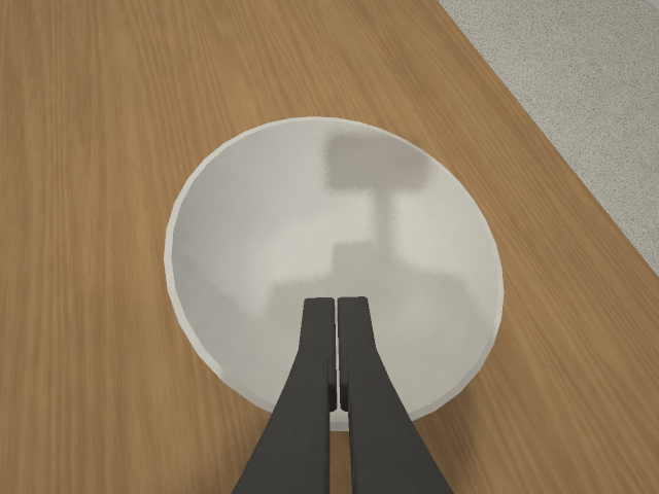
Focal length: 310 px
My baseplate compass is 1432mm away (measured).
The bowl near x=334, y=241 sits 202mm from the camera.
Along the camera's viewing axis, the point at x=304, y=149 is 201mm out.
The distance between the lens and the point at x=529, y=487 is 163mm.
